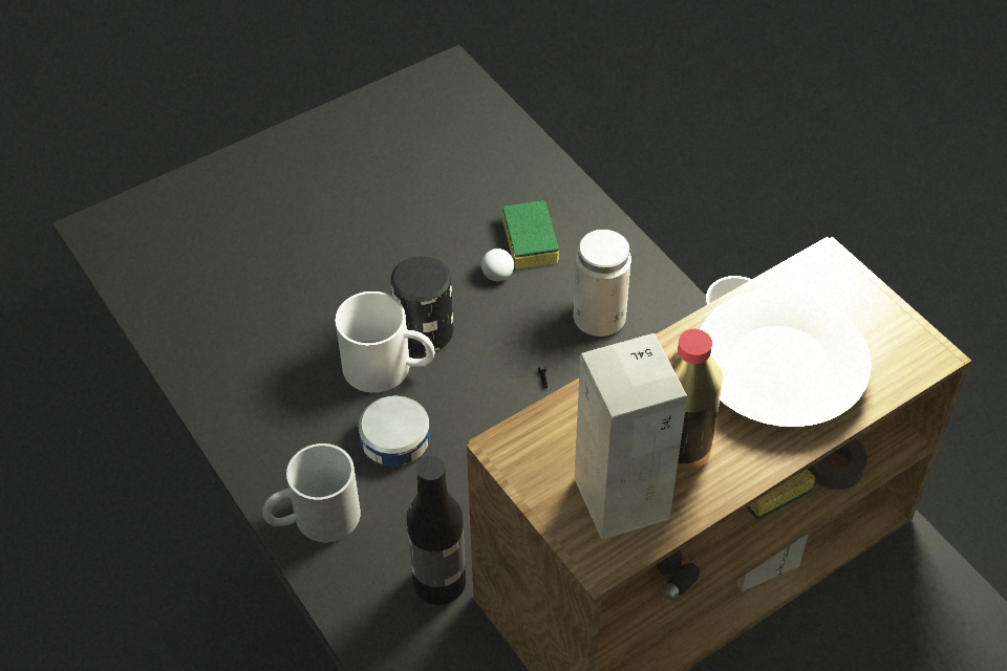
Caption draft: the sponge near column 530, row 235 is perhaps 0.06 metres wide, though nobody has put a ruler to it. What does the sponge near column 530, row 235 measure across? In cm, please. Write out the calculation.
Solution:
Depth ~ 205.1 cm
Edge pixels: (507, 240), (553, 228)
Apparent span = sqrt((553 - 507)**2 + (240 - 228)**2) = 48 px
Focal length ~ 1550 px
Real span = depth * apparent span / focal length = 205.1 * 48 / 1550 = 6.4 cm
